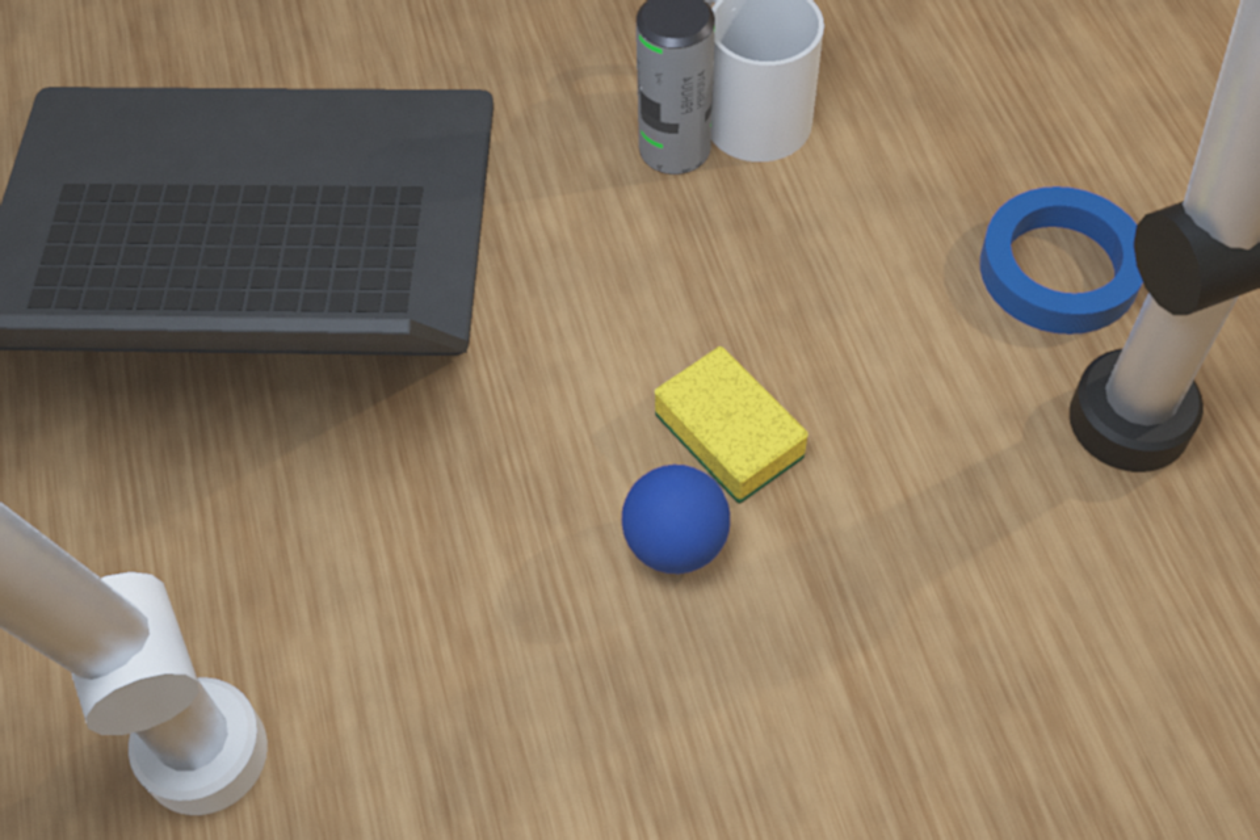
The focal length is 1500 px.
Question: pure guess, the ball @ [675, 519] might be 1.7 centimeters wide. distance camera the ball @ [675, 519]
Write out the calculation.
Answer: True size ~ 6.5 cm
Endpoints: (621, 519), (730, 519)
Size in the image = 730 - 621 = 109 px
Distance from the camera = focal length * true size / size in the image = 1500 * 6.5 / 109 = 89.4 cm
